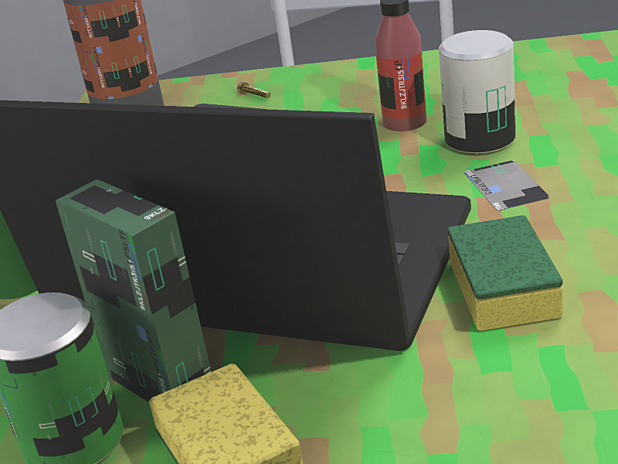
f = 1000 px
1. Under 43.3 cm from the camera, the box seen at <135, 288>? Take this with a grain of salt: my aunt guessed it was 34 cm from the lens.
no
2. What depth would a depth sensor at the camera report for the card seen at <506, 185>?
97.1 cm
